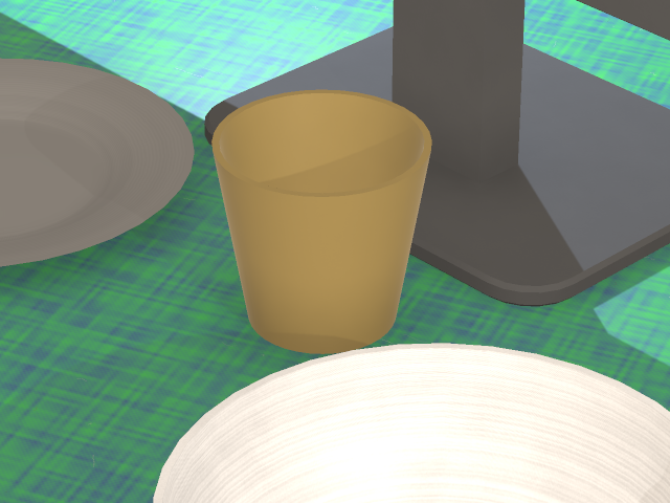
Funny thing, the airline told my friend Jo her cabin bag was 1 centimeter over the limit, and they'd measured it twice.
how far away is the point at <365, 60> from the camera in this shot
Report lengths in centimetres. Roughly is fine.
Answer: 126
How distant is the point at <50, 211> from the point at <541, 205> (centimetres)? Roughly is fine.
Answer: 21
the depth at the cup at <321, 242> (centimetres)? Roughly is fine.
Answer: 102
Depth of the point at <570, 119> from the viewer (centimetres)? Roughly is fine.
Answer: 120
